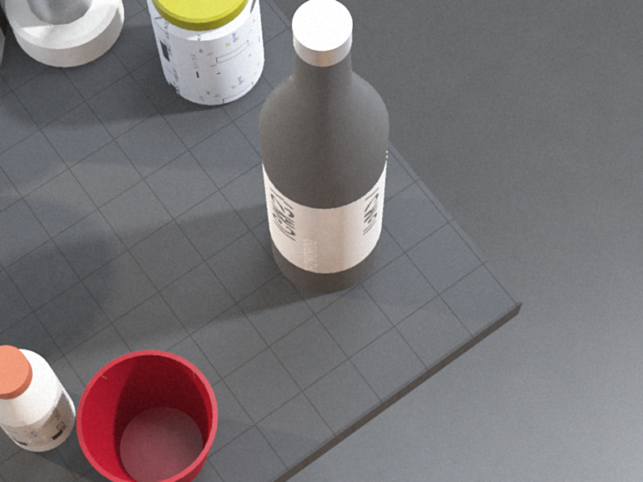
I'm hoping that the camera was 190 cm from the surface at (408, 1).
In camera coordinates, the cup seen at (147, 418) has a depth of 94.4 cm.
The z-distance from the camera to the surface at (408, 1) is 202.2 cm.
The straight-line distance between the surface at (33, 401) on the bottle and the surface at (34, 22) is 30.3 cm.
